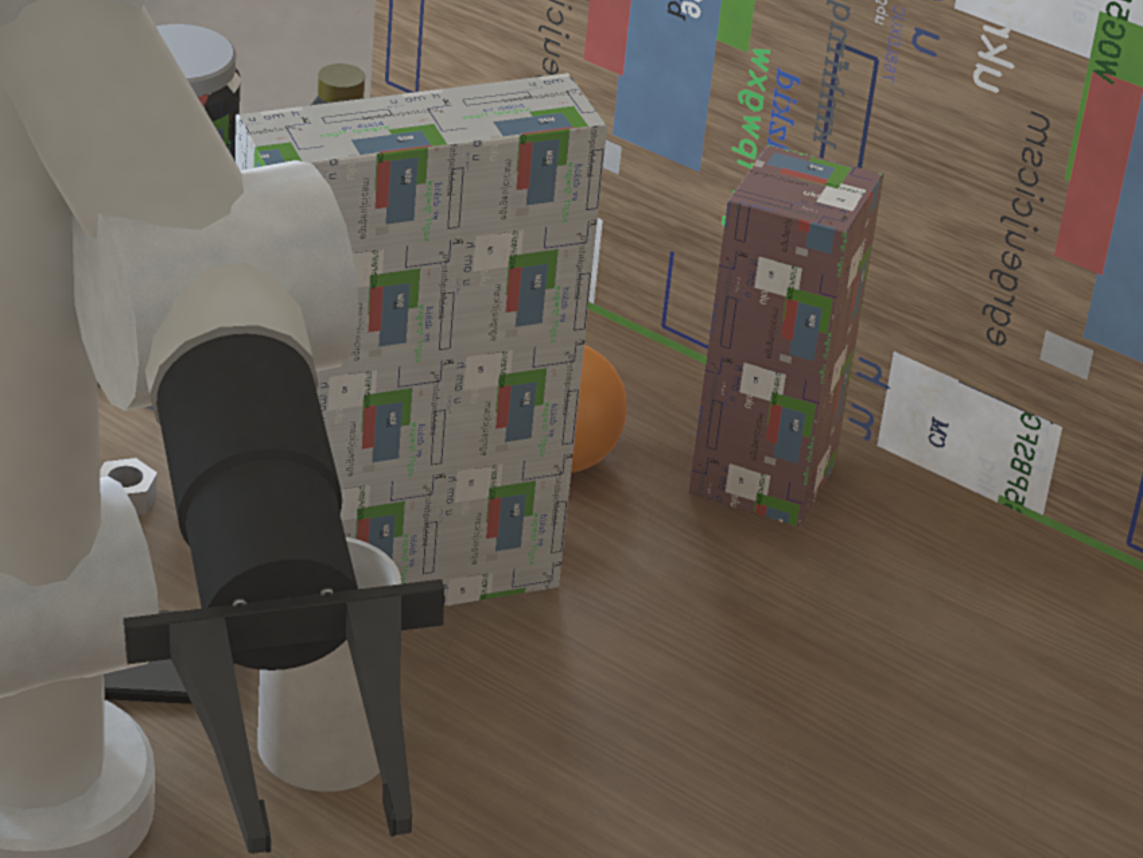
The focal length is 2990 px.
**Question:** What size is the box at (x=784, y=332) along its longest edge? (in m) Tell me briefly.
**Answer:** Somewhere around 0.2 m.

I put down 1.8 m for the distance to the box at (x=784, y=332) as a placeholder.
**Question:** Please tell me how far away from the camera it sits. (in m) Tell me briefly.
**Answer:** Depth: 1.7 m.

